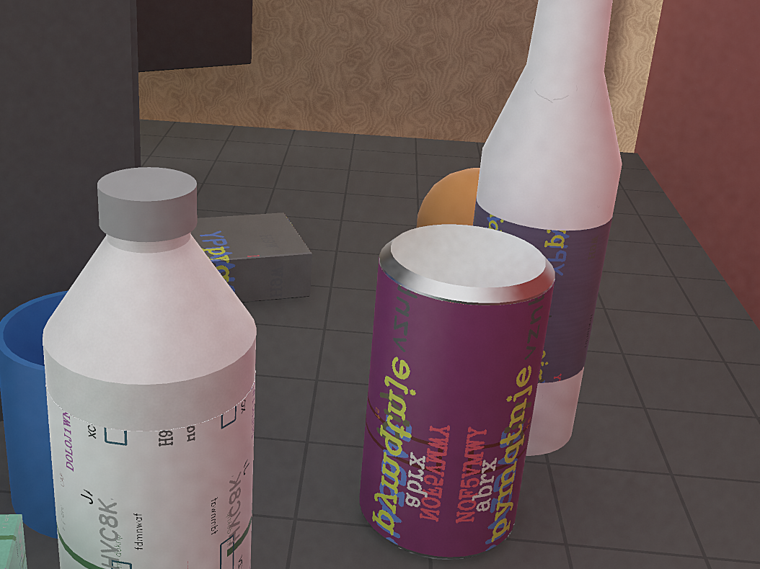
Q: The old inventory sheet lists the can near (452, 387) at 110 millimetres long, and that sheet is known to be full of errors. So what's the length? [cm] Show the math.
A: Depth ≈ 39.1 cm
Opposite edges: (442, 559), (470, 225)
Apparent size = √((470 - 442)² + (559 - 225)²) = 335 px
Focal length ≈ 990 px
True size = depth × apparent size / focal length = 39.1 × 335 / 990 = 13.2 cm
